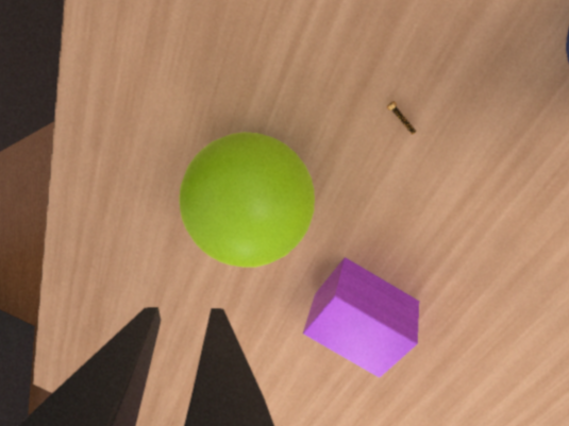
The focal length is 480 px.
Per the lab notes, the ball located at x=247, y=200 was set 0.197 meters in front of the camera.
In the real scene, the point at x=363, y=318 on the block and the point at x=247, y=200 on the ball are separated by 0.096 meters, point to point.
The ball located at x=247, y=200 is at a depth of 0.197 meters.
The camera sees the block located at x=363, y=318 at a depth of 0.247 meters.
